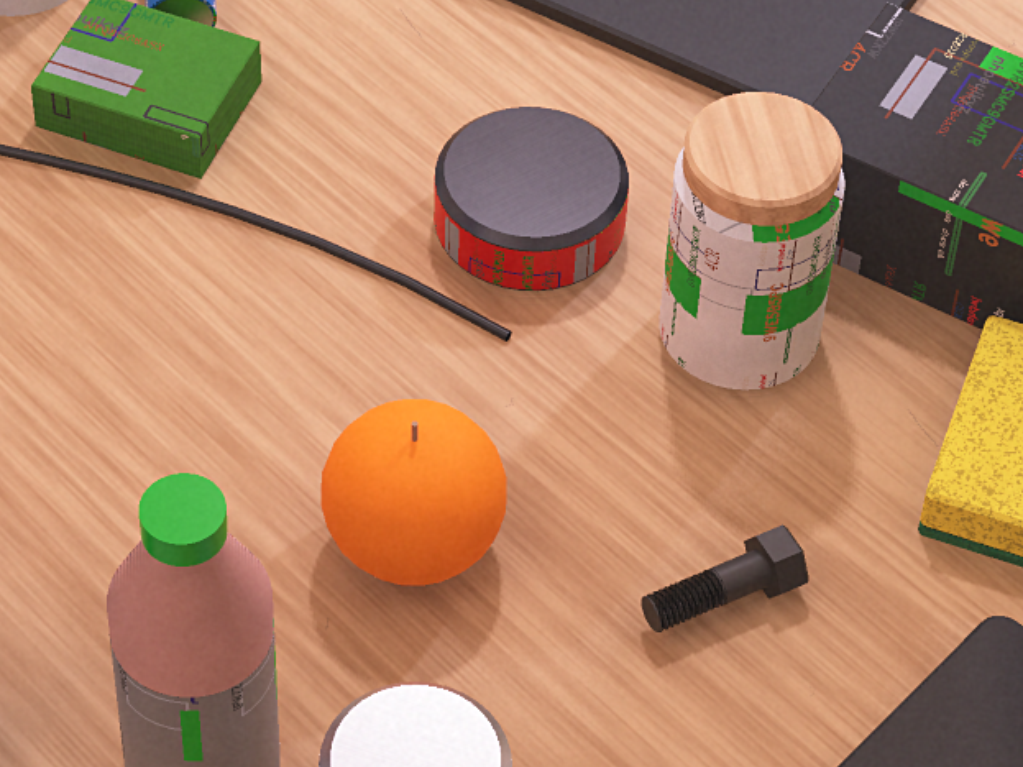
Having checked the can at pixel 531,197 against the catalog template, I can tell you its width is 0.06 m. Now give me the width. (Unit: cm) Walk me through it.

Actual span ≈ 6.0 cm (given)
There's nothing to calculate: the width is 6.0 cm.
